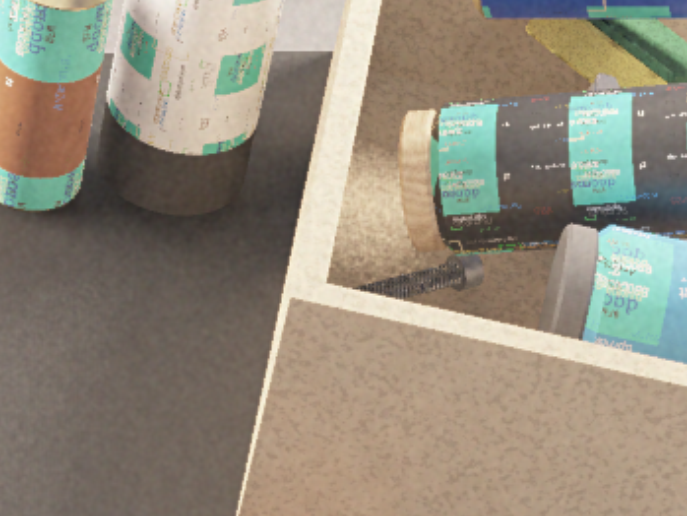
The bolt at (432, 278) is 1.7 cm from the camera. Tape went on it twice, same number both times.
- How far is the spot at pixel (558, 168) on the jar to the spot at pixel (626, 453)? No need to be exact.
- About 0.2m
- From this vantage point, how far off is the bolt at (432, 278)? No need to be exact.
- Roughly 1.7m. The 1.7 cm figure must have the wrong number or unit.
